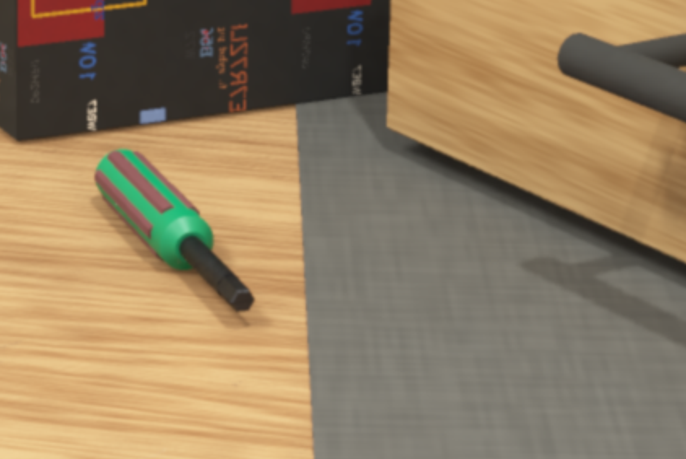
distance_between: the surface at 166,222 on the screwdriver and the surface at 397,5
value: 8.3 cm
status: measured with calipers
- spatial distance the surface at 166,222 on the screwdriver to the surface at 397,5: 8.3 cm
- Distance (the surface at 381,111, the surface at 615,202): 9.5 cm
